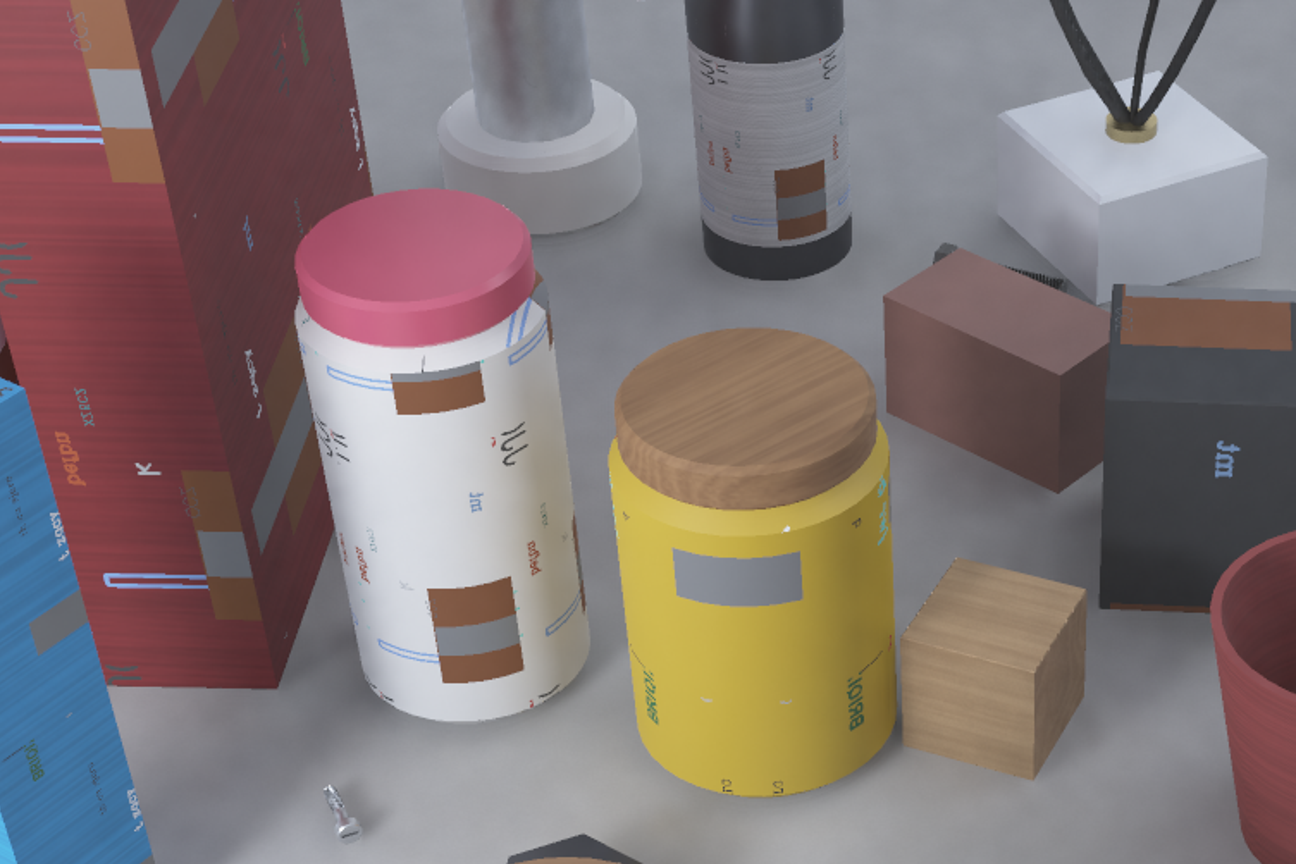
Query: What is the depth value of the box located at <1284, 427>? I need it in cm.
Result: Around 85.6 centimeters.
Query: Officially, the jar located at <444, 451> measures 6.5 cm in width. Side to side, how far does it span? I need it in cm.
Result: 6.5 centimeters.
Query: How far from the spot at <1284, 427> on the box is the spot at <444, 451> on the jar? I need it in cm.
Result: Around 23.9 centimeters.
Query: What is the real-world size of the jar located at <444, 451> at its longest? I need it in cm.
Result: Around 15.1 centimeters.
